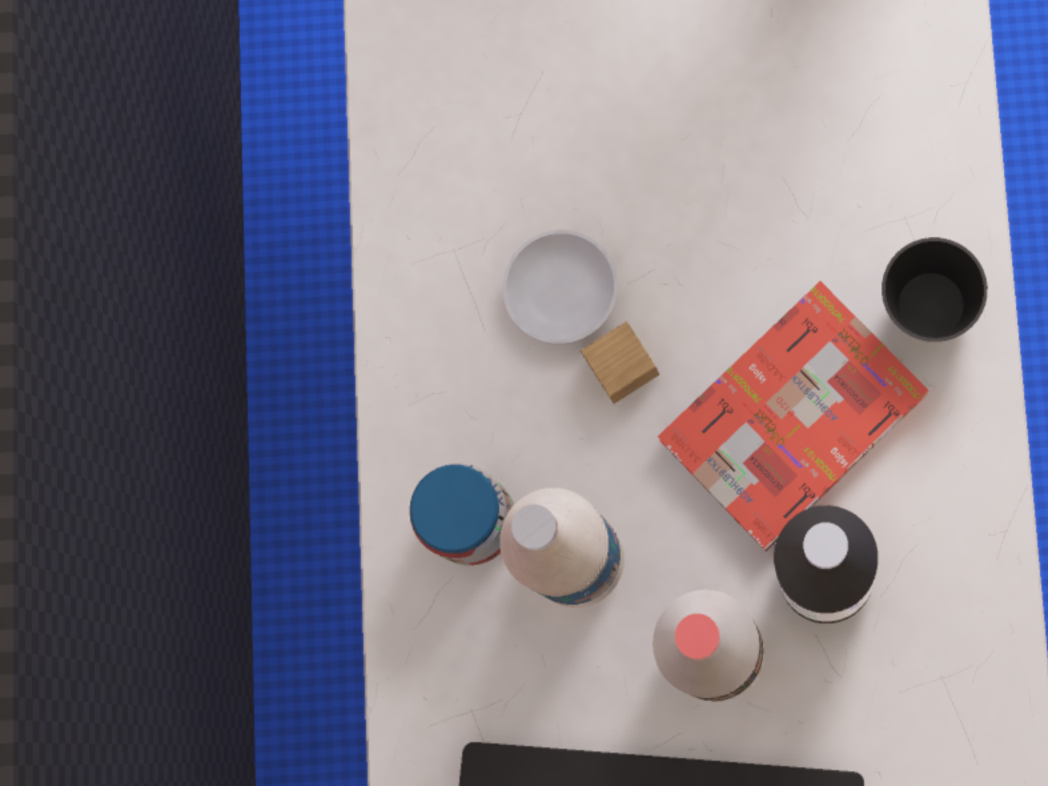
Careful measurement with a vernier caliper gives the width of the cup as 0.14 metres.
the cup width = 0.14 metres.
